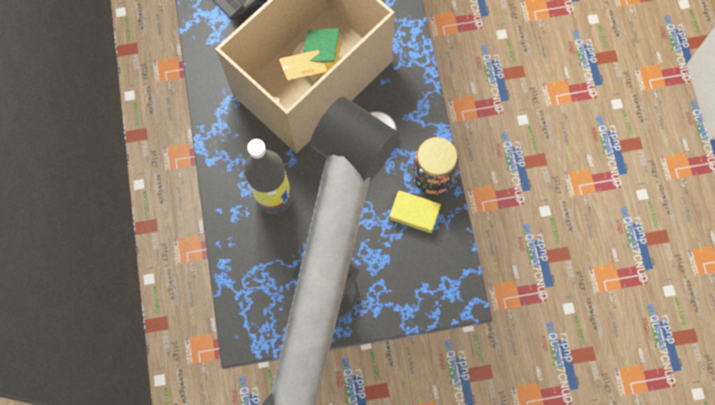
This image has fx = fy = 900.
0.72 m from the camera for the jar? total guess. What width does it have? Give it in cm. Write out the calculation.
Distance from the camera ≈ 178.9 cm
Edge pixels: (414, 162), (455, 168)
Apparent span = √((455 - 414)² + (168 - 162)²) = 41 px
Physical span = distance from the camera × apparent span / focal length = 178.9 × 41 / 900 = 8.1 cm
